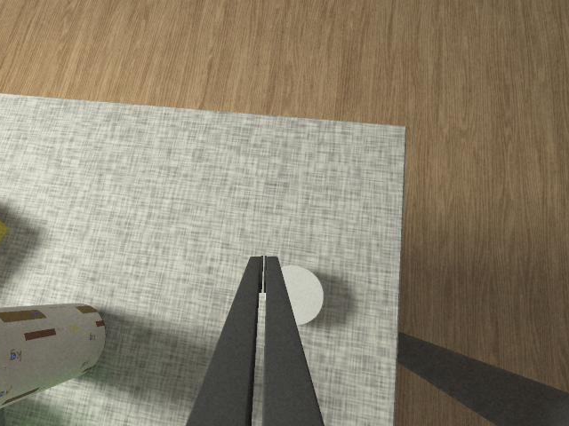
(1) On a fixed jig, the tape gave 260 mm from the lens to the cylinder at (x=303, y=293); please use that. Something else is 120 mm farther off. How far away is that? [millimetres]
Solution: That comes to 380 mm.
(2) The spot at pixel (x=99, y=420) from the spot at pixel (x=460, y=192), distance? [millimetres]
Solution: Measured point to point, the spot at pixel (x=99, y=420) and the spot at pixel (x=460, y=192) are 1264 mm apart.
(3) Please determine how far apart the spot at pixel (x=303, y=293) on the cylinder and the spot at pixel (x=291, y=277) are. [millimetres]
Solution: Between the spot at pixel (x=303, y=293) on the cylinder and the spot at pixel (x=291, y=277), the distance is 17 mm.
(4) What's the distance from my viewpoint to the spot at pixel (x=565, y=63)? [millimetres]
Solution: Relative to the camera, the spot at pixel (x=565, y=63) sits at a depth of 1324 mm.
